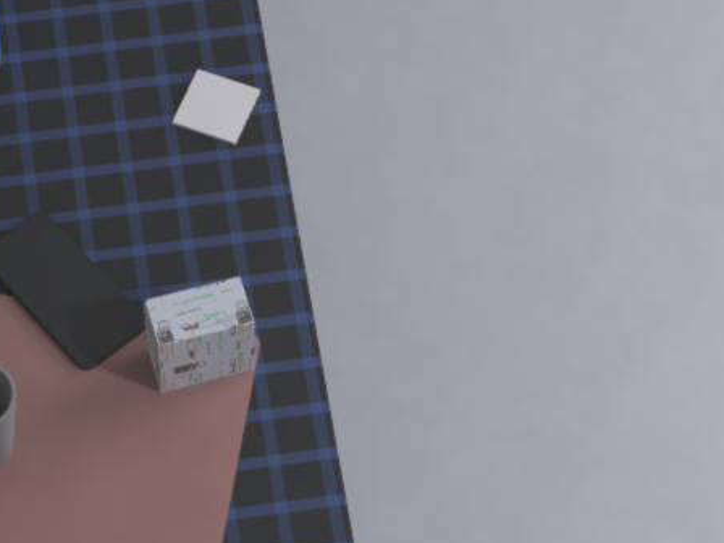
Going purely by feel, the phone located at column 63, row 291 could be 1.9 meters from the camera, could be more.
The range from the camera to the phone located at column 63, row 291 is 2.47 meters.
